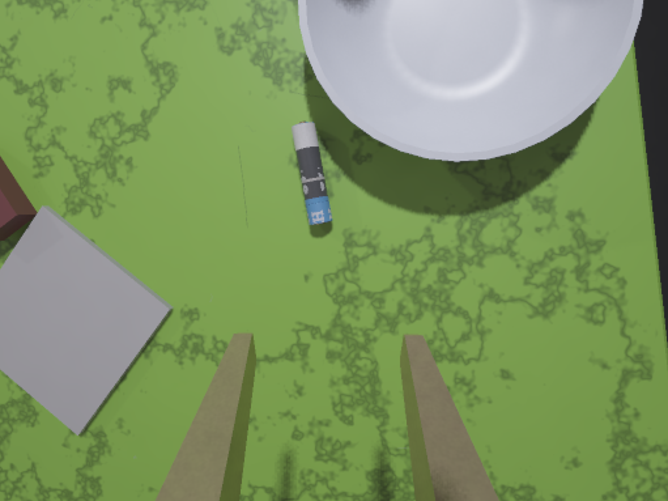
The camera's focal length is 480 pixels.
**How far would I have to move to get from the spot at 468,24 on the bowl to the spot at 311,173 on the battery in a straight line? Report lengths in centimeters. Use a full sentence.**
A string stretched from the spot at 468,24 on the bowl to the spot at 311,173 on the battery would measure 9 cm.

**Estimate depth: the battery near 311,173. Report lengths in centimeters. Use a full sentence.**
The distance from the camera to the battery near 311,173 is 20.3 cm.

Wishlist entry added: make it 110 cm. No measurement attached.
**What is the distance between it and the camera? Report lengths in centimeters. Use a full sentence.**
The camera is separated from the battery near 311,173 by 20.3 cm.

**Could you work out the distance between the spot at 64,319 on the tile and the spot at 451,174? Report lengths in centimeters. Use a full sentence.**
The straight-line distance between the spot at 64,319 on the tile and the spot at 451,174 is 19.5 cm.

